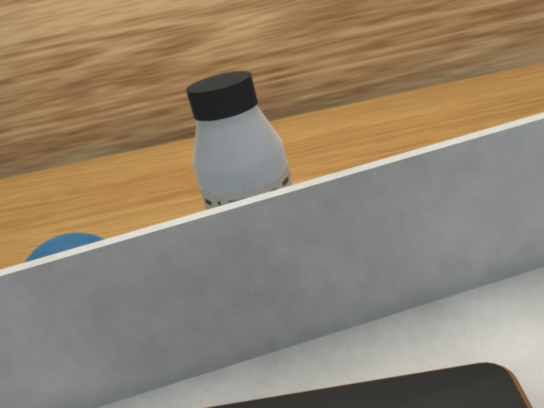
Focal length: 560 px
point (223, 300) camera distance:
23 centimetres.
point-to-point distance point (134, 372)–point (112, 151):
40 centimetres.
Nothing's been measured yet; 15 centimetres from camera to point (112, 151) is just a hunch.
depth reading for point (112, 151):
60 centimetres.
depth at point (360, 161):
42 centimetres.
